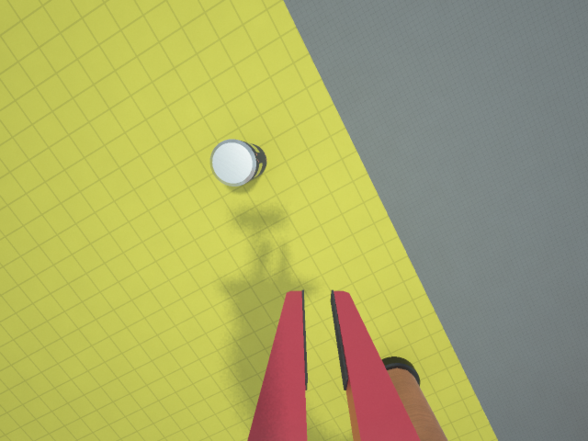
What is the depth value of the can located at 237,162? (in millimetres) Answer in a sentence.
The can located at 237,162 is at a depth of 325 mm.
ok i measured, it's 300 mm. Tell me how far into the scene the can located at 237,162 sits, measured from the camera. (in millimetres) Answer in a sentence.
The distance between the lens and the can located at 237,162 is 300 mm.
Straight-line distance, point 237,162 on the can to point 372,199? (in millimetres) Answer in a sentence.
The 3D distance between point 237,162 on the can and point 372,199 comes to 222 mm.
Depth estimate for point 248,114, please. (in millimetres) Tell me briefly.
Measured from the camera, point 248,114 is 407 mm away.
